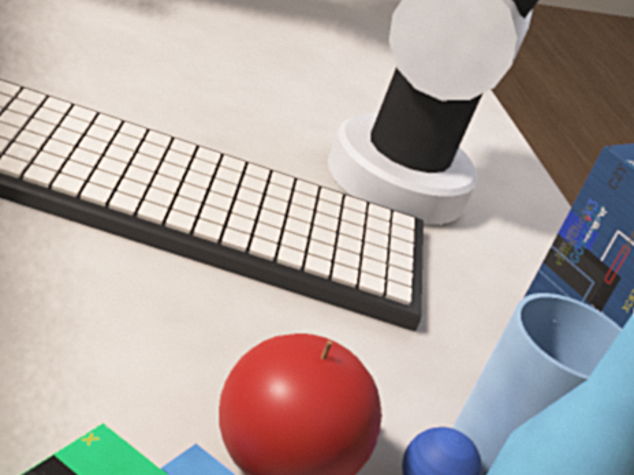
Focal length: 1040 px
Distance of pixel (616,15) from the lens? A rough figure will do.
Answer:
~4.33 m
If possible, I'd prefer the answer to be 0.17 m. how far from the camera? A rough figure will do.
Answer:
~4.33 m
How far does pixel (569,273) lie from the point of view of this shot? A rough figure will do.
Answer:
~0.64 m
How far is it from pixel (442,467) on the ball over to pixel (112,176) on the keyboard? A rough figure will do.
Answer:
~0.3 m
